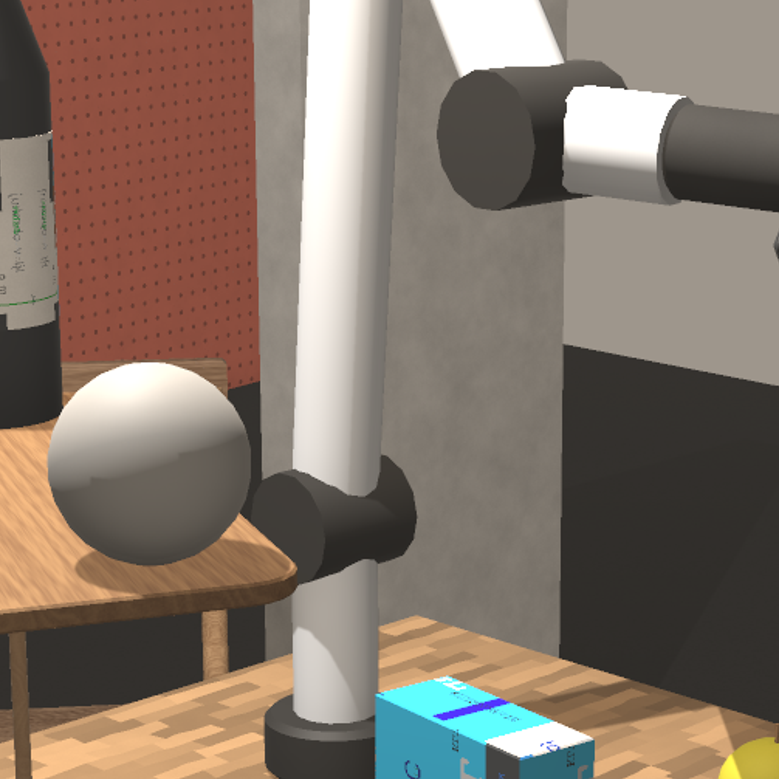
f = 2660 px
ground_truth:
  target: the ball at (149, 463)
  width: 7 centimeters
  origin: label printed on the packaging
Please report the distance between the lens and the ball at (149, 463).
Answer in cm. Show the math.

Physical span ≈ 7.0 cm (your figure)
Opposite edges: (48, 463), (250, 463)
Span in pixels = 250 - 48 = 202 px
Distance from the camera = focal length * physical span / span in pixels = 2660 * 7.0 / 202 = 92.2 cm
